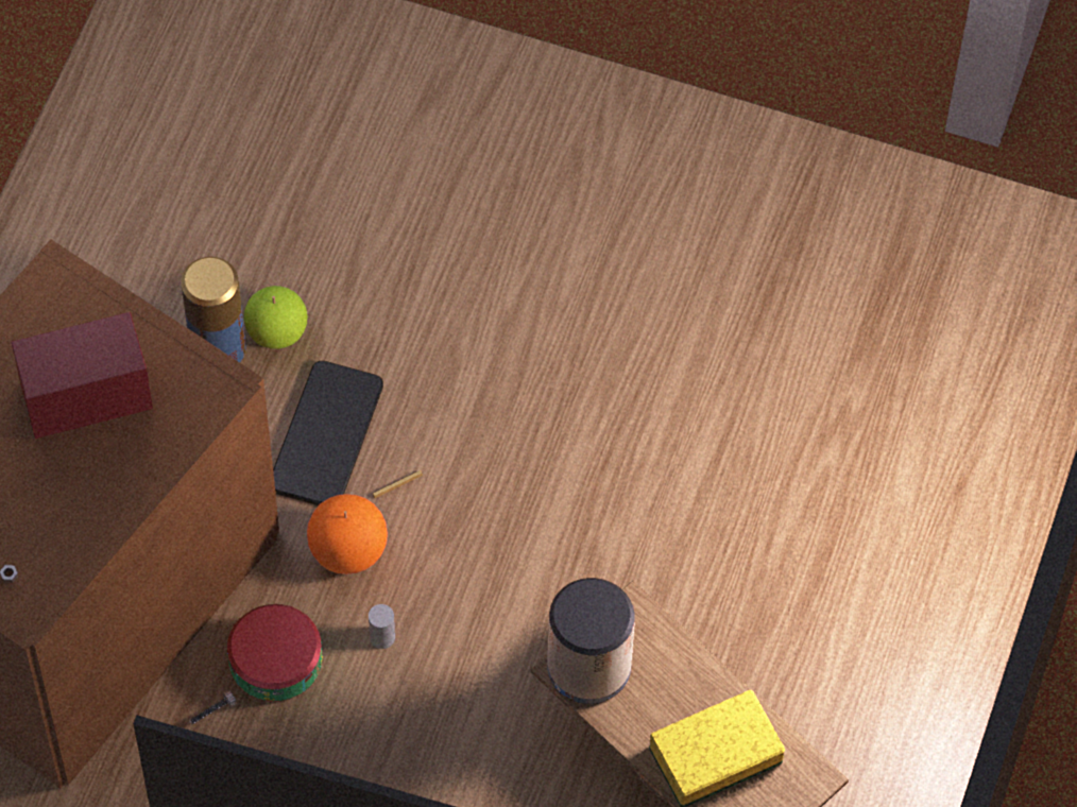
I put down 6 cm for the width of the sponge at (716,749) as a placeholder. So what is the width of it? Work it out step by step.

Depth ≈ 333.1 cm
Edge pixels: (700, 711), (733, 785)
Apparent size = sqrt((733 - 700)^2 + (785 - 711)^2) = 81 px
Focal length ≈ 3830 px
Real size = depth * apparent size / focal length = 333.1 * 81 / 3830 = 7.0 cm
